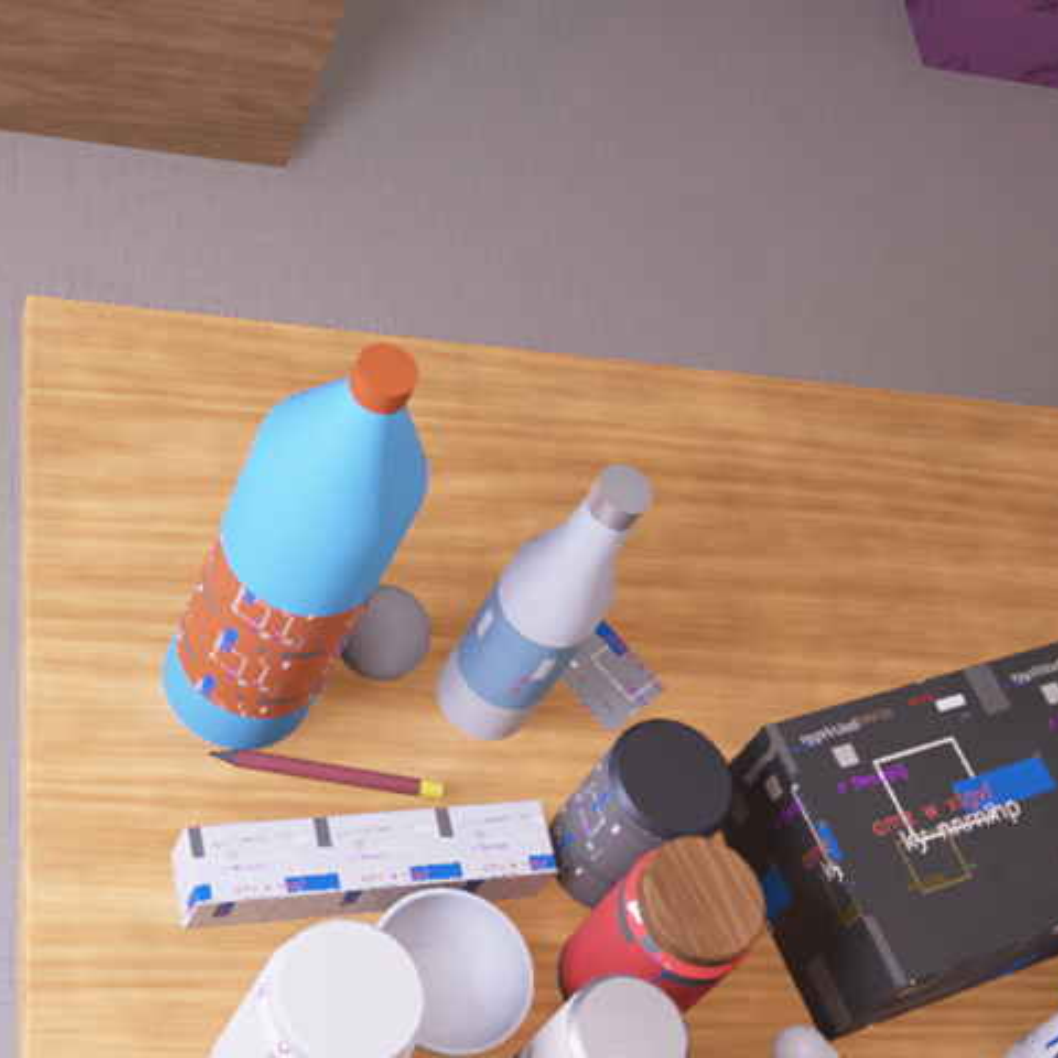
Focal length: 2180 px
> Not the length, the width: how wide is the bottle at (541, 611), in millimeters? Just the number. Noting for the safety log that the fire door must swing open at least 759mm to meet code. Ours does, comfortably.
56
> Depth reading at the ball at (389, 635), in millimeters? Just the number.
1242
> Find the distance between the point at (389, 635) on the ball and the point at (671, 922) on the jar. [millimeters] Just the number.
243
